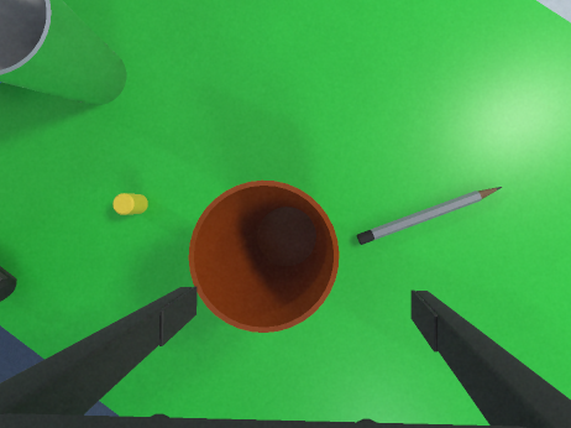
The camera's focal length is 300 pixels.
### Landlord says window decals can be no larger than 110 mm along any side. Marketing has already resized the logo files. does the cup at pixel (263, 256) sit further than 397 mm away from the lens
No.

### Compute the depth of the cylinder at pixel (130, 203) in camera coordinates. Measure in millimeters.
275

